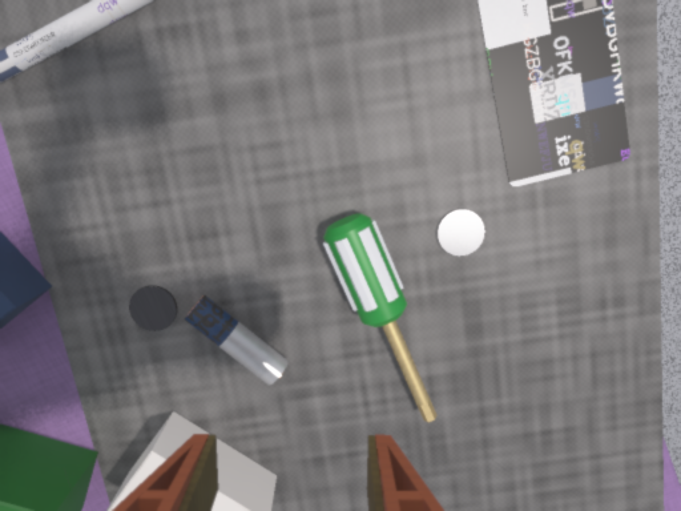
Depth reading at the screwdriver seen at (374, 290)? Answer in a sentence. Measured from the camera, the screwdriver seen at (374, 290) is 234 millimetres away.
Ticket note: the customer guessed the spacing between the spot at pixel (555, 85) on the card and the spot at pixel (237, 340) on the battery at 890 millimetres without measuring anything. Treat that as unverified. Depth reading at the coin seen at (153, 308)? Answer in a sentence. The camera is separated from the coin seen at (153, 308) by 256 millimetres.
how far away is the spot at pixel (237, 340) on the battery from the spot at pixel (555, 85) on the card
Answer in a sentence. Measured point to point, the spot at pixel (555, 85) on the card and the spot at pixel (237, 340) on the battery are 177 millimetres apart.
